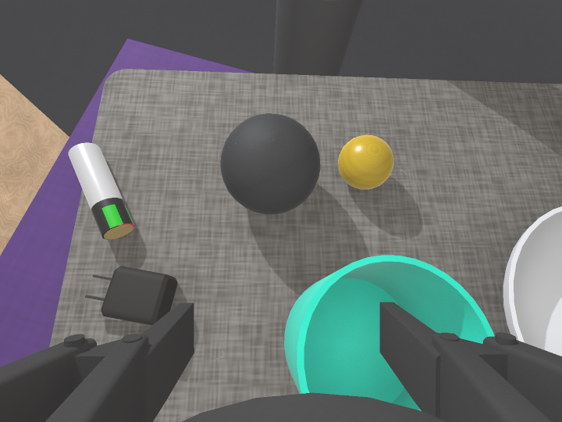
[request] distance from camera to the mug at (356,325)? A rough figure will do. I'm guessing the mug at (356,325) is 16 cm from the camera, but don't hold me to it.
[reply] 21 cm
